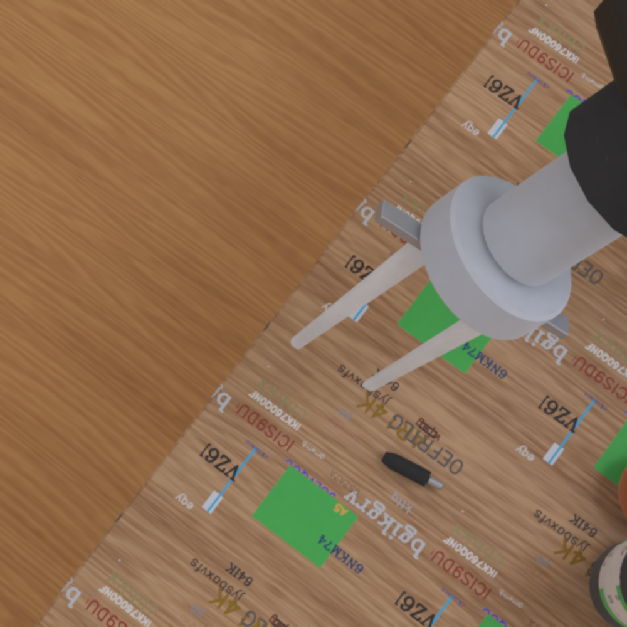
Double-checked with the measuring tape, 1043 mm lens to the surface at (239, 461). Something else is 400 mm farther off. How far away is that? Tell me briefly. That comes to 1443 mm.
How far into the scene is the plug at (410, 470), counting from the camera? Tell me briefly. The camera is 1028 mm from the plug at (410, 470).
